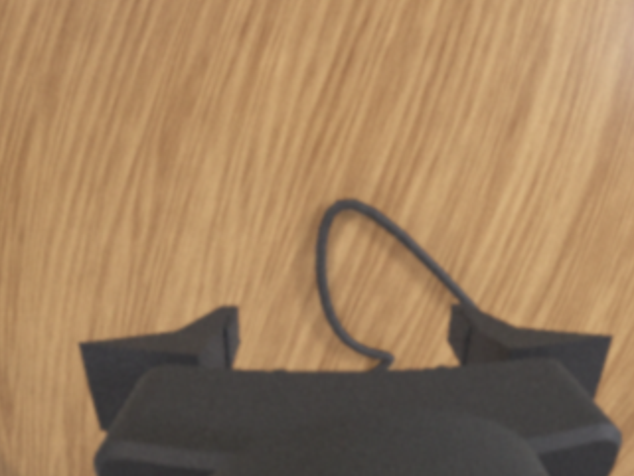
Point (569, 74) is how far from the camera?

The z-distance from the camera to point (569, 74) is 8.9 inches.

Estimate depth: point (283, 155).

Relative to the camera, point (283, 155) sits at a depth of 9.4 inches.

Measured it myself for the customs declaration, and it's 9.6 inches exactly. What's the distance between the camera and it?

The depth of point (283, 155) is 9.6 inches.

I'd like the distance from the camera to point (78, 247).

Seen from the camera, point (78, 247) lies at a depth of 10.1 inches.

